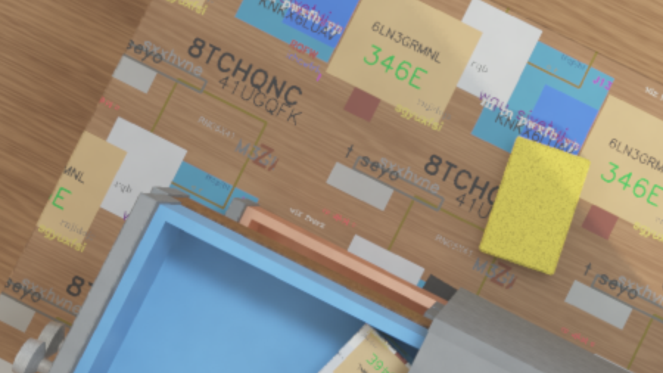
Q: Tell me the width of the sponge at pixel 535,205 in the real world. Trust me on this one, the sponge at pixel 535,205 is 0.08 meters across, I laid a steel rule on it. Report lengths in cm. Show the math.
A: Actual size ≈ 8.0 cm (from the question)
There's nothing to calculate: the width is 8.0 cm.
